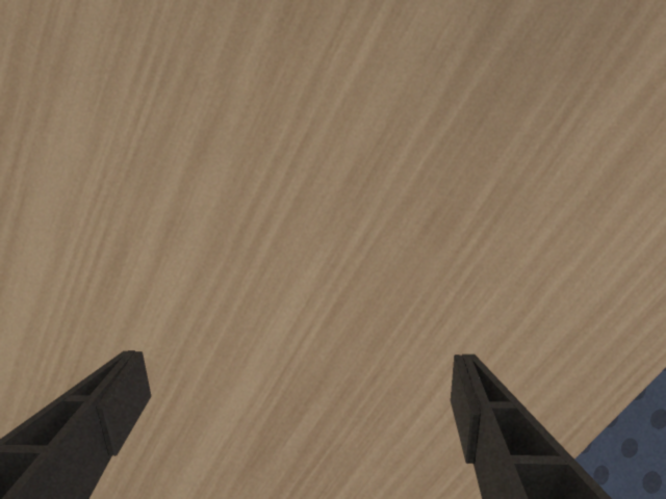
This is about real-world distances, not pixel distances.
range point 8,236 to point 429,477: 24.4 cm
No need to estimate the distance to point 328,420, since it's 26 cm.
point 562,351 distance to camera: 23.5 cm
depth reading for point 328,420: 26 cm
